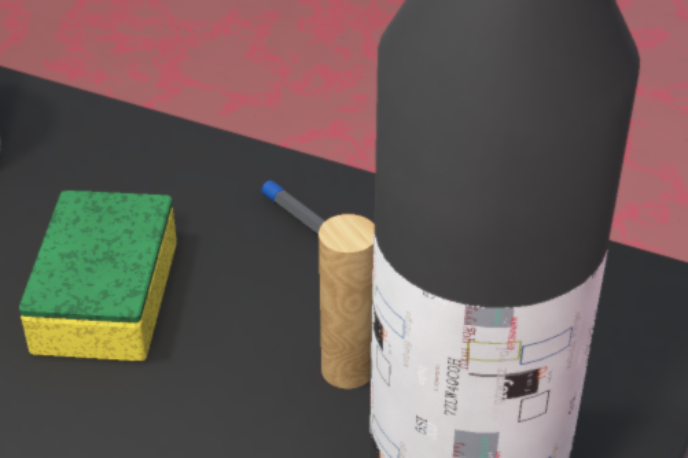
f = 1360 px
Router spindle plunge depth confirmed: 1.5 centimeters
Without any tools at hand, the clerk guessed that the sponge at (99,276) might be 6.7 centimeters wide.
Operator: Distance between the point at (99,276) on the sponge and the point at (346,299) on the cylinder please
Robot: 13.5 centimeters
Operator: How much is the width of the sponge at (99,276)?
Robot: 6.6 centimeters
